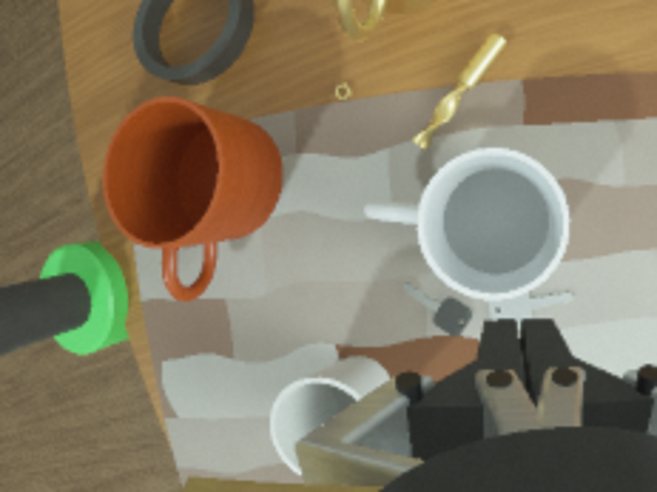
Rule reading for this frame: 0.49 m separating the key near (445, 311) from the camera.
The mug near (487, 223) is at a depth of 0.473 m.
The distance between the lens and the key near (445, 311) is 0.49 m.
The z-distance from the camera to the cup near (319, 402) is 0.503 m.
